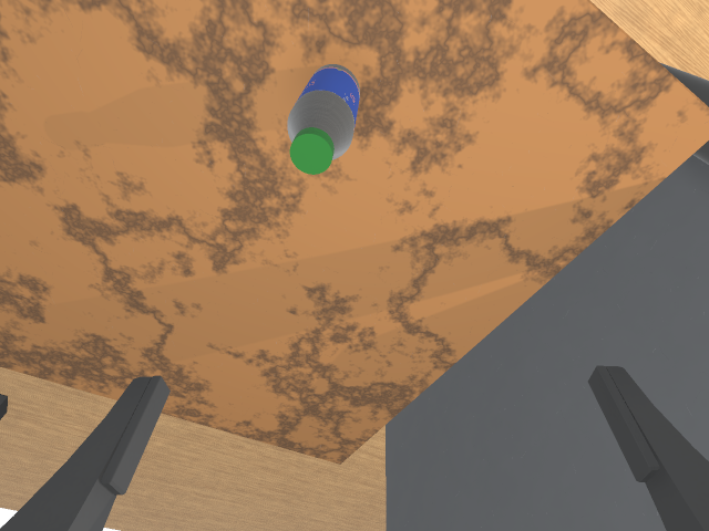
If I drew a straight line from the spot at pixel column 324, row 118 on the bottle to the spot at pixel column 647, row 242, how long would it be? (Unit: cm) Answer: Roughly 55.2 cm.
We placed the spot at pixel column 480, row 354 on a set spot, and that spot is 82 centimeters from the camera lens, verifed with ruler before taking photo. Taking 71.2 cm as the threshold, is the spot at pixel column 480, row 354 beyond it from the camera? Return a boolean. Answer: True
